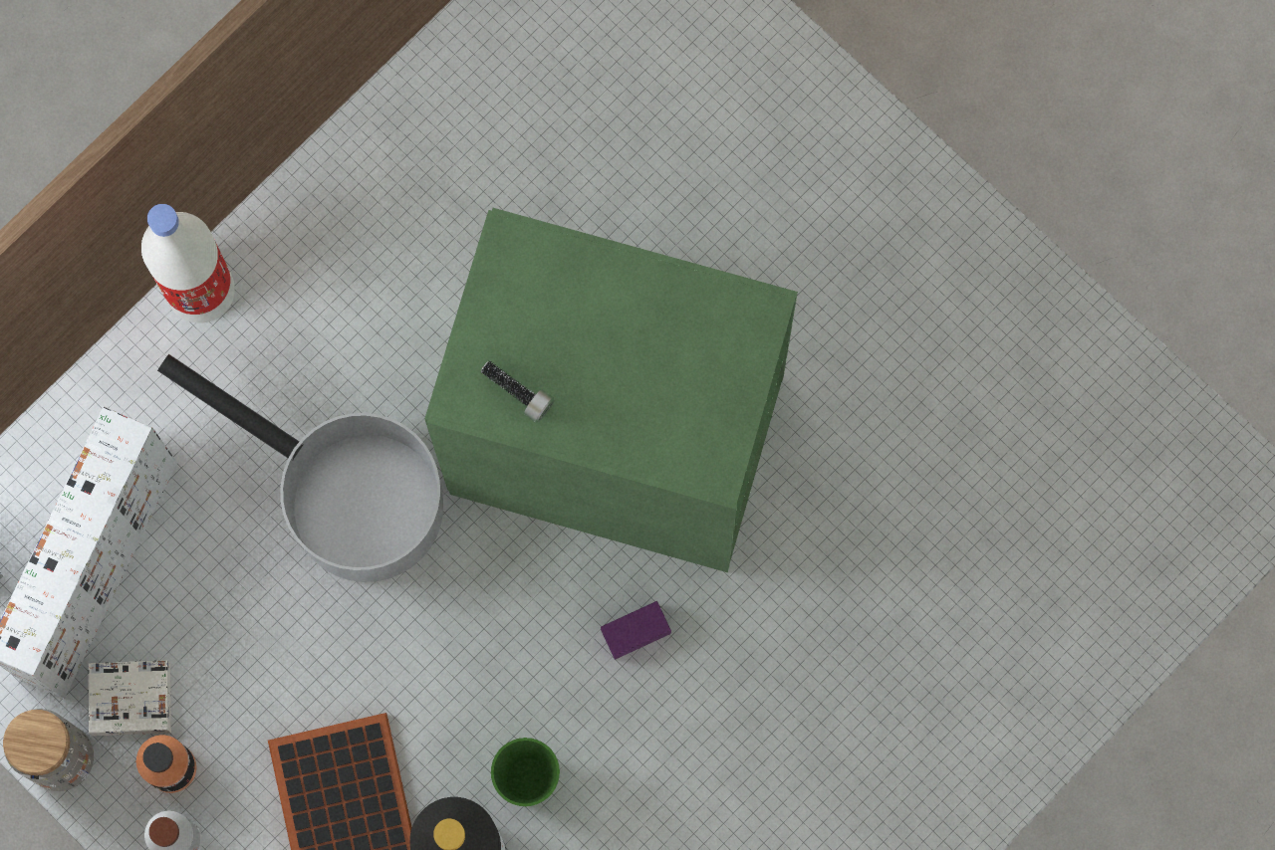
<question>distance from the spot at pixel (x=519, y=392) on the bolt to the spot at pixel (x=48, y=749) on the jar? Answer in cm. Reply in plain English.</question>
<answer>The spot at pixel (x=519, y=392) on the bolt and the spot at pixel (x=48, y=749) on the jar are 64 cm apart.</answer>
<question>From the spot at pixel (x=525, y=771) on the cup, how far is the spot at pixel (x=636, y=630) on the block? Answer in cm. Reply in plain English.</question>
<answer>The vector from the spot at pixel (x=525, y=771) on the cup to the spot at pixel (x=636, y=630) on the block has a length of 19 cm.</answer>
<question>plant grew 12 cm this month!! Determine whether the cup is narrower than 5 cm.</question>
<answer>No.</answer>
